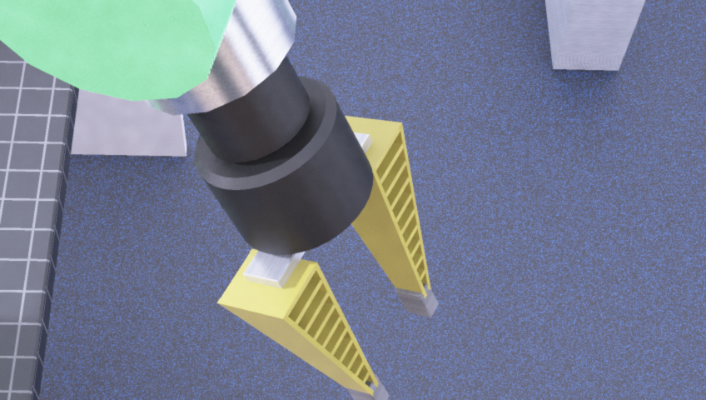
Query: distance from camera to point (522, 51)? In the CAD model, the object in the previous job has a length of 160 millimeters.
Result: 2125 millimeters
